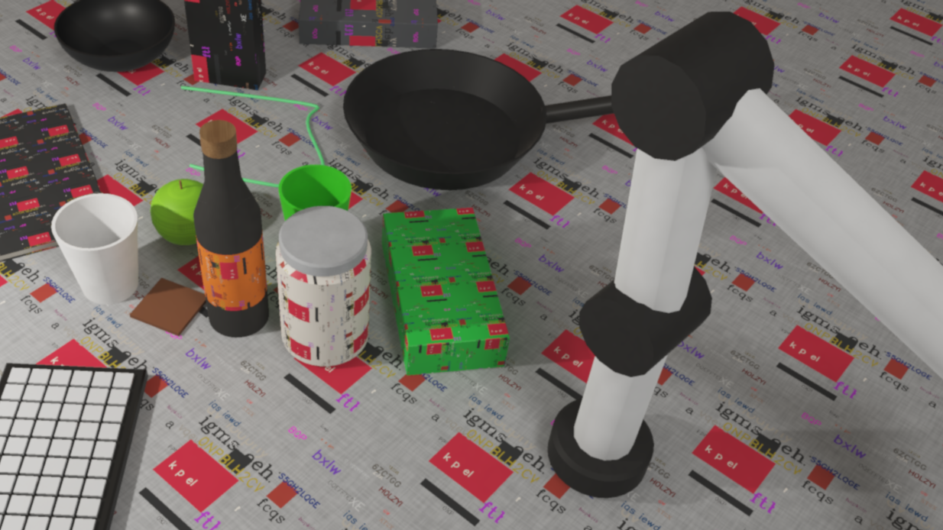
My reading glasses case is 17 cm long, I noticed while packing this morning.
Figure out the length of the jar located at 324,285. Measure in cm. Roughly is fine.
15

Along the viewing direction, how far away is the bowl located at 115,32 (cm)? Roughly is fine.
131

